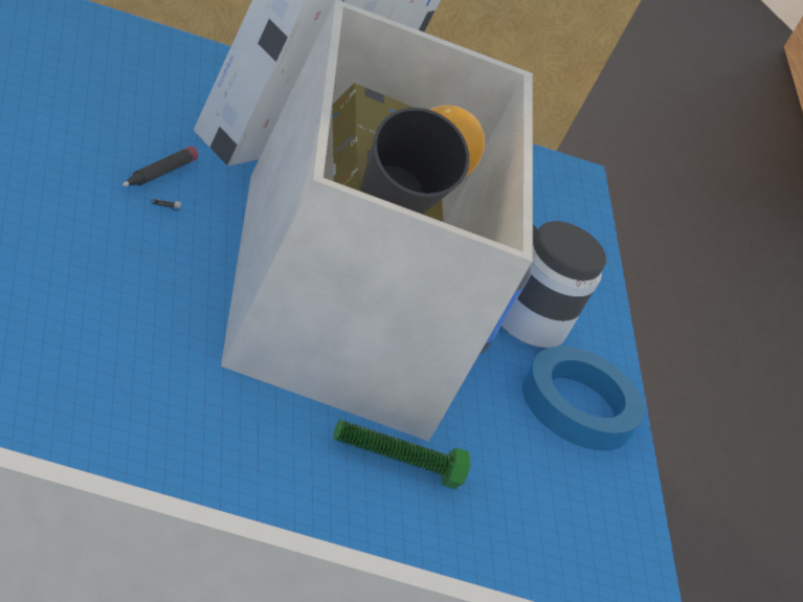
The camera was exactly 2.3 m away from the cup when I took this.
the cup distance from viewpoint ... 2.3 m
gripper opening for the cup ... 0.09 m
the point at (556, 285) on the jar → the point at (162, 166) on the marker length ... 0.39 m
